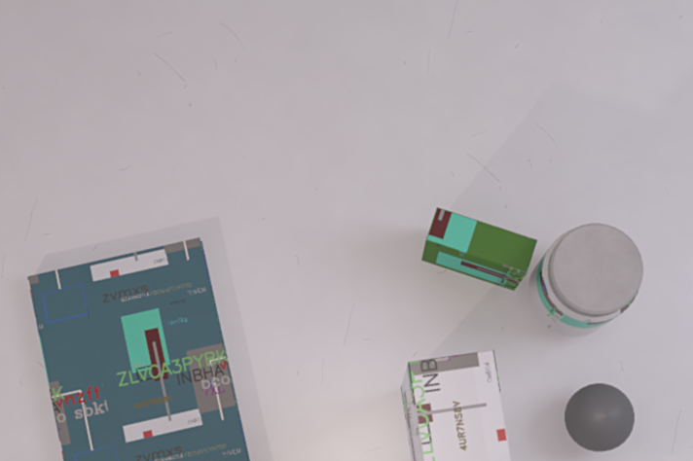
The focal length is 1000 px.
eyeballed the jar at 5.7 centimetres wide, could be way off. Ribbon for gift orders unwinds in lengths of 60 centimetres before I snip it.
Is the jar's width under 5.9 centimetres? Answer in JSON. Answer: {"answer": false}
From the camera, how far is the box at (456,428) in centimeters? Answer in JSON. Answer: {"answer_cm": 68.7}
